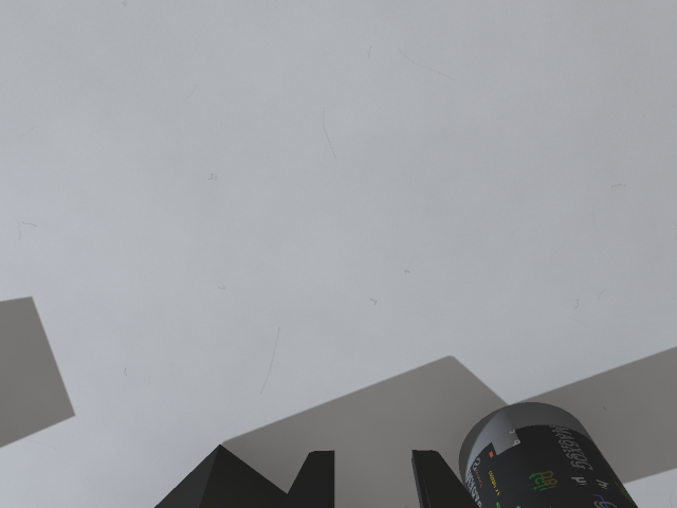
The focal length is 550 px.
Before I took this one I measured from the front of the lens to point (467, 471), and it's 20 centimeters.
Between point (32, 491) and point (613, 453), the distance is 23 centimeters.
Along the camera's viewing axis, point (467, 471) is 20 centimeters out.
